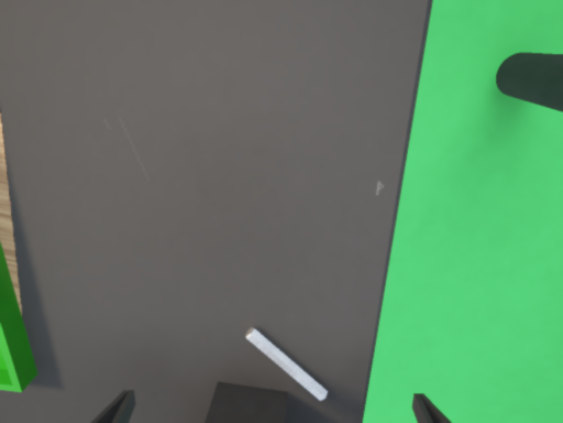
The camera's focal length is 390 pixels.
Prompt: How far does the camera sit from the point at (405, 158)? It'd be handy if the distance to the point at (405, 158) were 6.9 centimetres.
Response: 14.3 centimetres

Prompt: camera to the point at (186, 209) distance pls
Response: 16 centimetres

